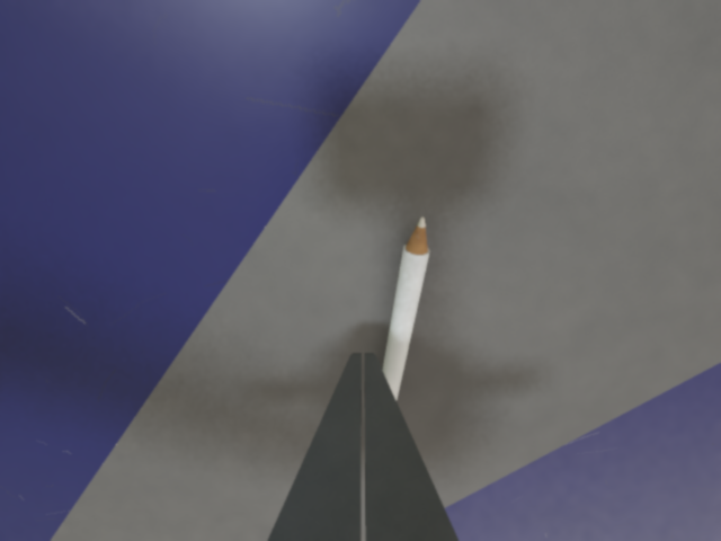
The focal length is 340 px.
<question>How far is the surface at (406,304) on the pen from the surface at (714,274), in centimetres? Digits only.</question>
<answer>12.2</answer>
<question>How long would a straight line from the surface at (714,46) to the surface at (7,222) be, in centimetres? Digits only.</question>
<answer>21.1</answer>
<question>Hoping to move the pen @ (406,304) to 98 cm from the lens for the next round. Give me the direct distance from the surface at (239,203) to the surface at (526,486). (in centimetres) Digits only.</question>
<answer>25.2</answer>
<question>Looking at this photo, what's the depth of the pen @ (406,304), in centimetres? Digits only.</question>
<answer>12.3</answer>
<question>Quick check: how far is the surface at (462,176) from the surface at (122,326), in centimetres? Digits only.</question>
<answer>13.9</answer>
